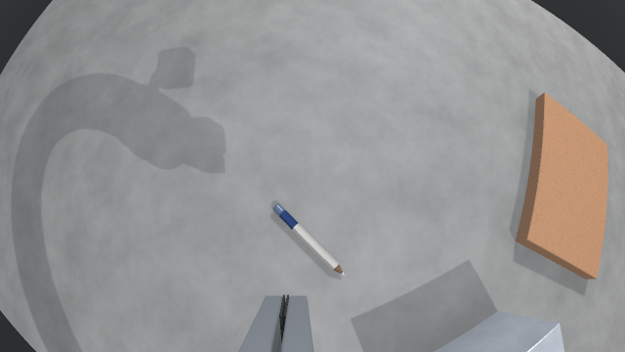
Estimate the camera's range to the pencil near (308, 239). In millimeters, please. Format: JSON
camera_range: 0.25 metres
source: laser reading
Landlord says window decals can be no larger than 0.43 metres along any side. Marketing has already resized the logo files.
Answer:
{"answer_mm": 250}
